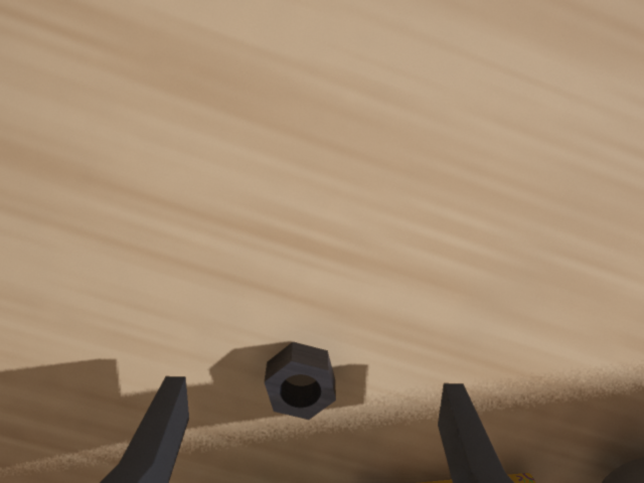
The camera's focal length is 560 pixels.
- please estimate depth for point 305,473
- 0.16m
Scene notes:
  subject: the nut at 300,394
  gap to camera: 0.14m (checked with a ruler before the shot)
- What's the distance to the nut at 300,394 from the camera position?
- 0.14m
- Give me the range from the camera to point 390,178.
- 0.121m
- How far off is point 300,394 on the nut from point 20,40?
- 0.099m
